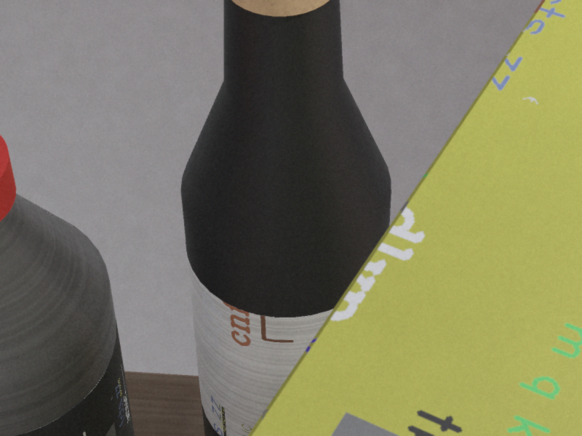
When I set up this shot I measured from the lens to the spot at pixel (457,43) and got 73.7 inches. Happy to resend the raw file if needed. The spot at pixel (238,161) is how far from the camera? Approx. 16.2 inches
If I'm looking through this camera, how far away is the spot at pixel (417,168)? Approx. 68.3 inches
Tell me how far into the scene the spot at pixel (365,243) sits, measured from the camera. Approx. 17 inches
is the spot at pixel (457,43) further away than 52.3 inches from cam Yep
